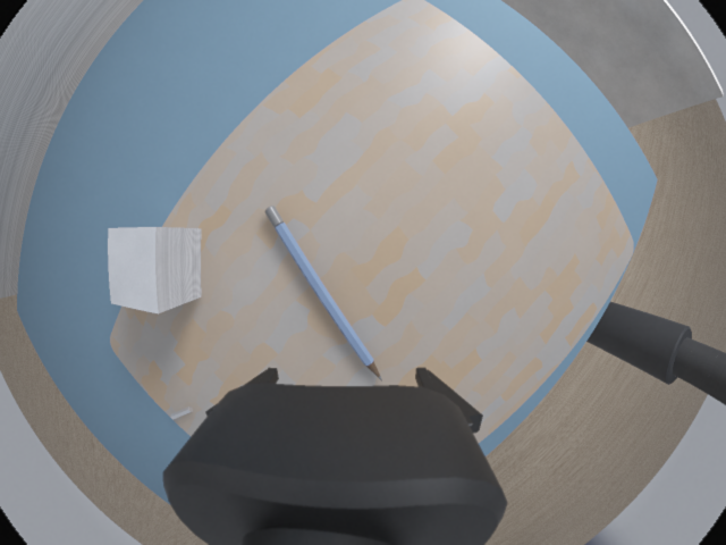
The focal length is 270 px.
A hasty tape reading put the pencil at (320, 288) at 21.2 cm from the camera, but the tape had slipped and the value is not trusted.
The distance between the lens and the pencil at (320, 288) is 16.9 cm.
